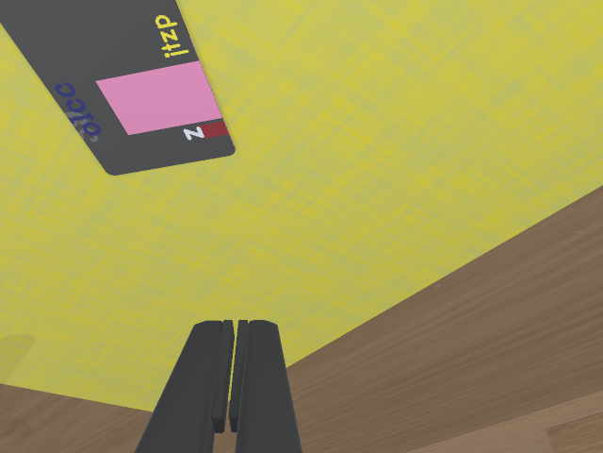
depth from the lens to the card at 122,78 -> 17.9 cm
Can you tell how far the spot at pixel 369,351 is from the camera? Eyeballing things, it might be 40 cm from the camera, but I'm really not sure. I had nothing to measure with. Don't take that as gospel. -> 36.8 cm
